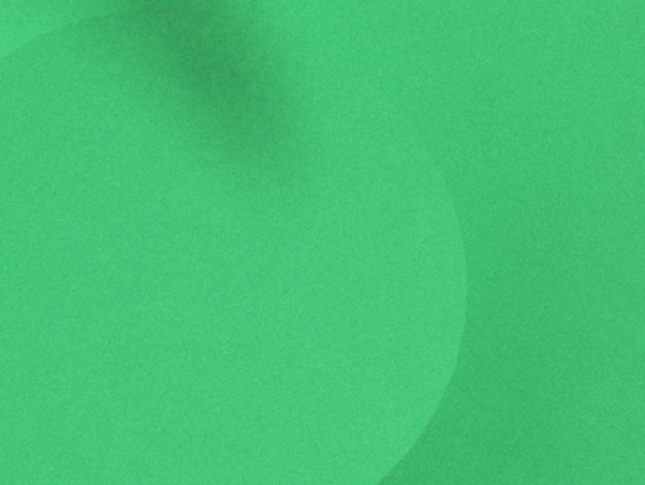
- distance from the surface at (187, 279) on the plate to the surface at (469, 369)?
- 5.3cm
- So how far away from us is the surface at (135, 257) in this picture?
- 18.9cm from the camera.
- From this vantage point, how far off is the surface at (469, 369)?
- Looks like 19.9cm.
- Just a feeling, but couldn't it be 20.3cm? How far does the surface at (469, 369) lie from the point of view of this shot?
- Approximately 19.9cm.
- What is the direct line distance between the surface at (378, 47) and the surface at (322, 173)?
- roughly 2.3cm
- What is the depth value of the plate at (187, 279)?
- Close to 19.1cm.
